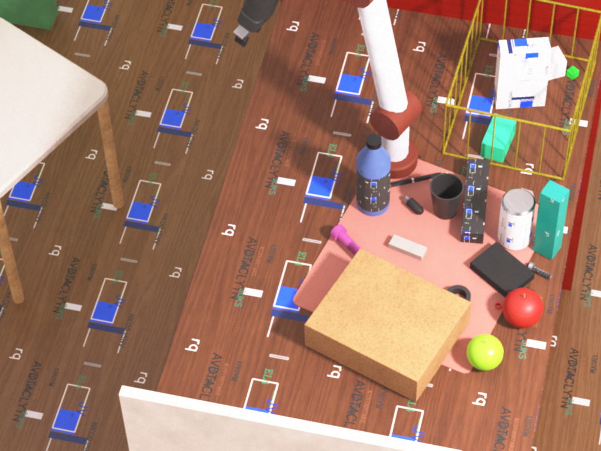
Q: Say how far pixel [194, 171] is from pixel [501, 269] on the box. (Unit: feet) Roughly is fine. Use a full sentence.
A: As the crow flies, pixel [501, 269] on the box to pixel [194, 171] is 5 ft.
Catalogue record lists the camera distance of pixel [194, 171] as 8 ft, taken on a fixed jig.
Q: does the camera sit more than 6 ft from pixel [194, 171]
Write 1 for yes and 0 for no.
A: 1
